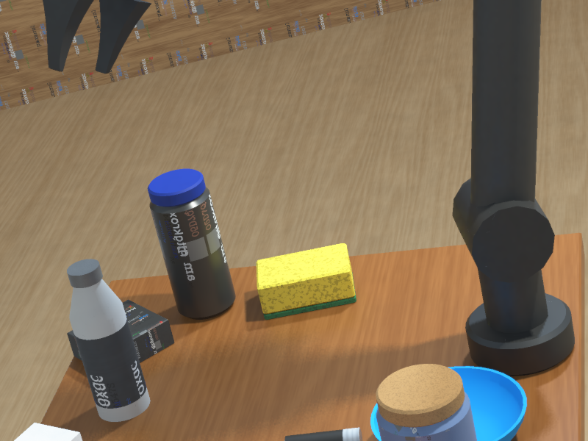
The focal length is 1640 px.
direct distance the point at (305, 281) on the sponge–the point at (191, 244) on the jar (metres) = 0.12
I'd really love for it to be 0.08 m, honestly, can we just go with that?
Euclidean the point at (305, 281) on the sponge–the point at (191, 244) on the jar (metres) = 0.12
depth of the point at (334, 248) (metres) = 1.66
